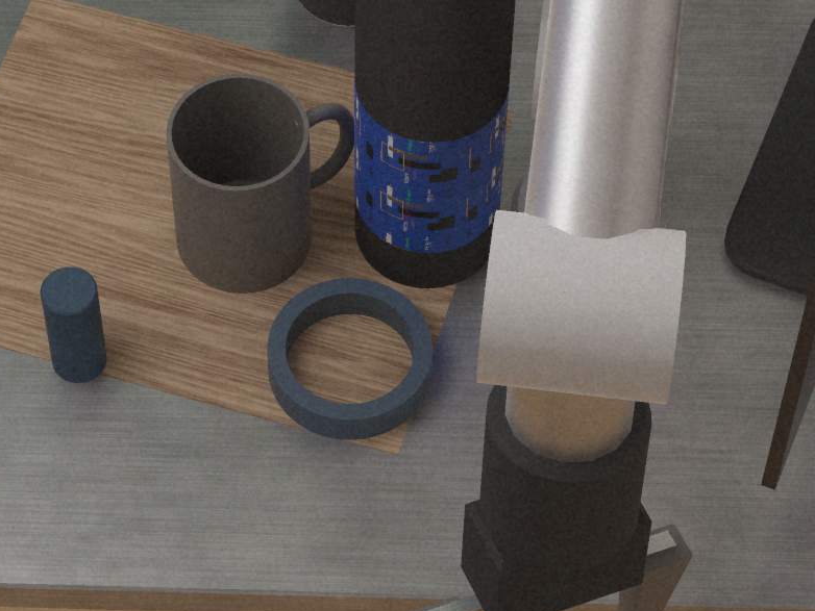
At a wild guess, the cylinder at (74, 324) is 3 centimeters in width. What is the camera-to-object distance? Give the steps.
True size ~ 3.3 cm
Edge pixels: (46, 329), (101, 320)
Size in the image = sqrt((101 - 46)**2 + (329 - 320)**2) = 56 px
Focal length ~ 2920 px
Depth = focal length * true size / size in the image = 2920 * 3.3 / 56 = 172.1 cm
